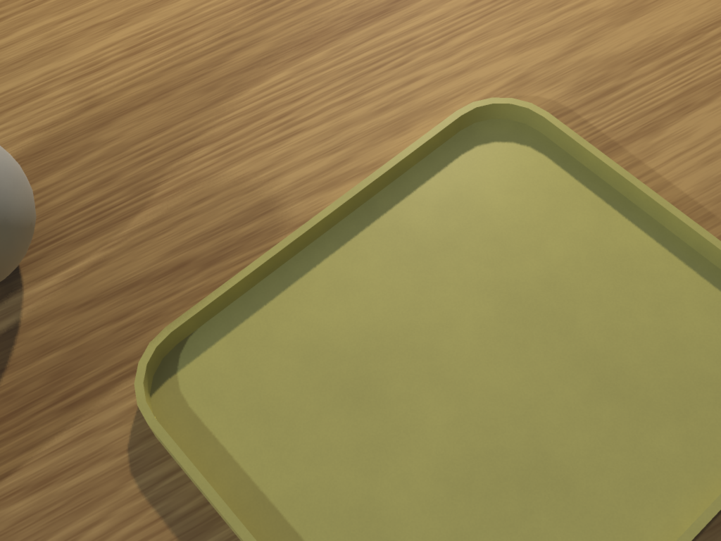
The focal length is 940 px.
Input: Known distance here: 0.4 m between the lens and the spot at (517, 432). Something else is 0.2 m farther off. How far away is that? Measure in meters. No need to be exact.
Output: Going by the figure you gave, it's 0.6 m.
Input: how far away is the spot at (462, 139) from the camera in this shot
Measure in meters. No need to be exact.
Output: 0.48 m.
